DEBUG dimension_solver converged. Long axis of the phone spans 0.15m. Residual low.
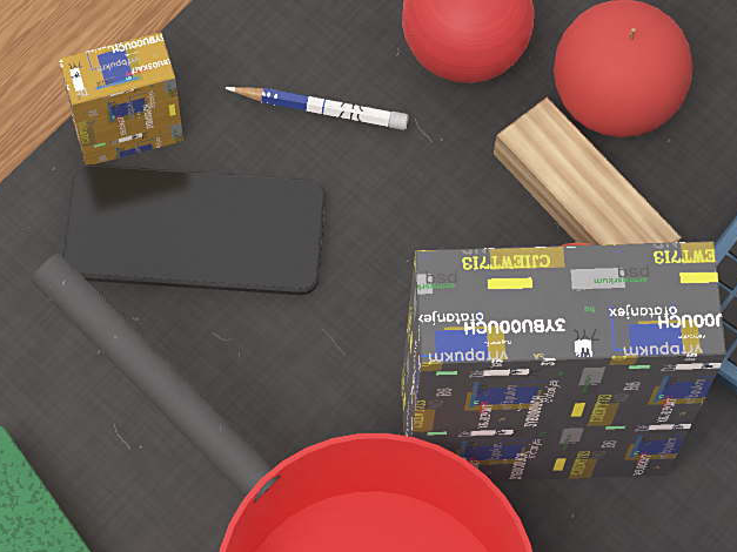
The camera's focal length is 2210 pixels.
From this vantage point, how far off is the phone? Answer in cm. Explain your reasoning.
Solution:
Actual size = 15.0 cm (from the question)
Opposite edges: (67, 221), (320, 238)
Size in the image = √((320 - 67)² + (238 - 221)²) = 254 px
Depth = focal length × actual size / size in the image = 2210 × 15.0 / 254 = 130.5 cm
